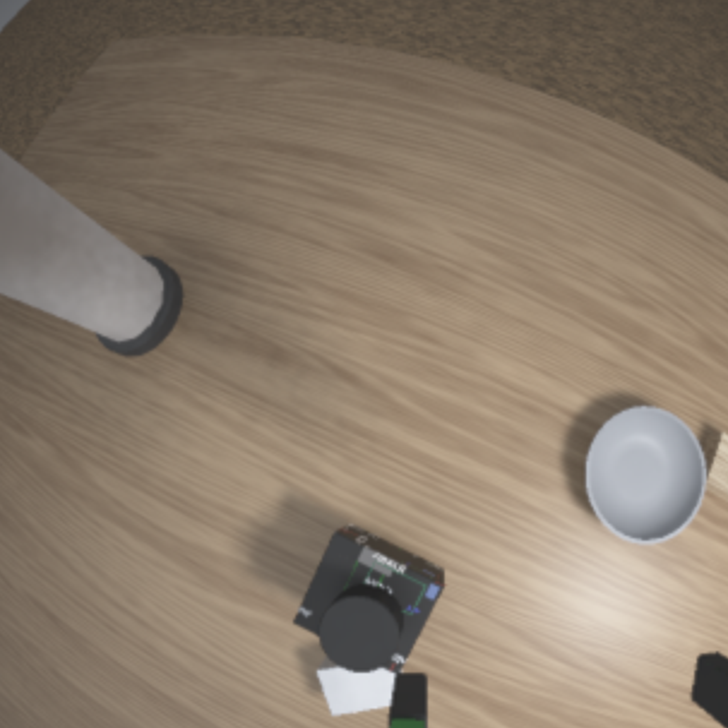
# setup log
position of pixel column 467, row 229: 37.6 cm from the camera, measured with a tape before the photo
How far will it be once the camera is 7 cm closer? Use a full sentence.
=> It works out to 30.6 cm.
